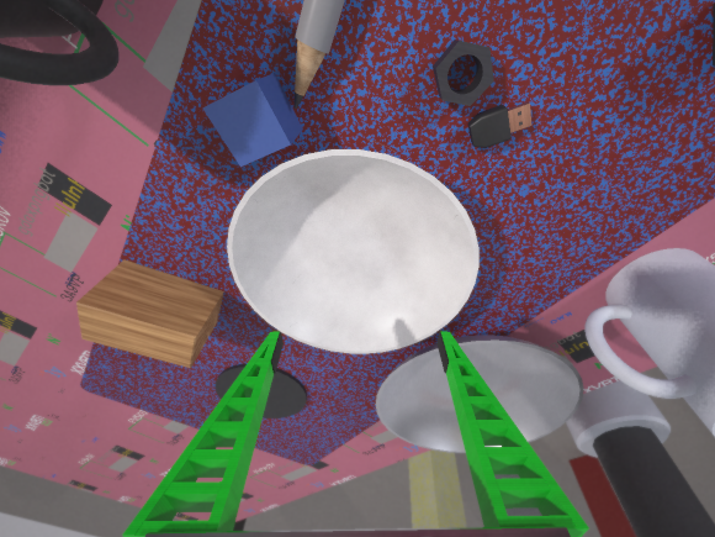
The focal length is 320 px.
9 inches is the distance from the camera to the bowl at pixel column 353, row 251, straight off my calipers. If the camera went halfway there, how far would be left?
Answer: 4.5 inches.
